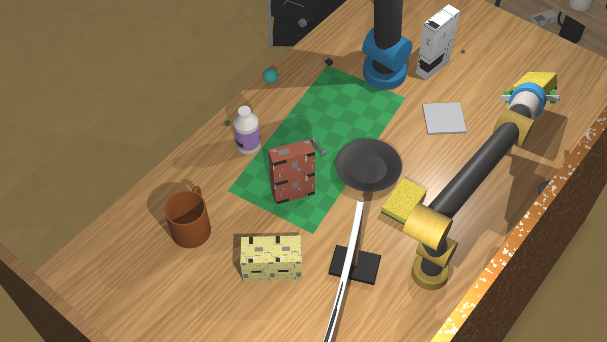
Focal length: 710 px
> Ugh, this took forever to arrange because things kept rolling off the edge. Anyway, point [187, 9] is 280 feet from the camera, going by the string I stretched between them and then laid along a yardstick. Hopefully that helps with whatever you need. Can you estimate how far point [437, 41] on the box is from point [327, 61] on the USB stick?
1 foot
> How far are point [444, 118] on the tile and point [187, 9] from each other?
5 feet
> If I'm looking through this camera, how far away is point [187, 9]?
It looks closer to 10 feet, so I'd double-check that 280 feet.
